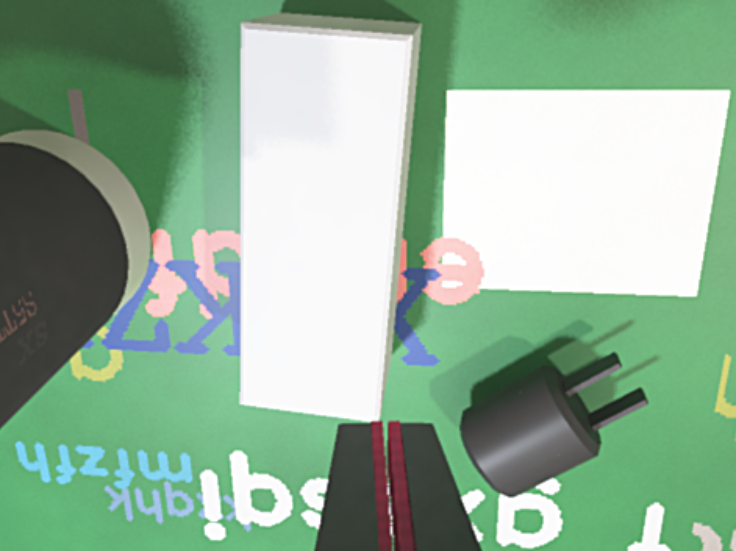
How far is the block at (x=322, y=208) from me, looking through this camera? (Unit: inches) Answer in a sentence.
That's 6.3 in.

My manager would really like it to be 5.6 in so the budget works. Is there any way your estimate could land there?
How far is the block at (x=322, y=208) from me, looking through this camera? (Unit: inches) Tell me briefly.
Roughly 6.3 in.

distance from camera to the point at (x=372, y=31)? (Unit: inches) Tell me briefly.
Somewhere near 5.8 in.

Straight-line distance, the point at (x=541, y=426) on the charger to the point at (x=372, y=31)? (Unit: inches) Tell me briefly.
About 4.2 in.

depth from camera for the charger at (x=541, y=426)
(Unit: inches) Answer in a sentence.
It's roughly 7.4 in from the lens.

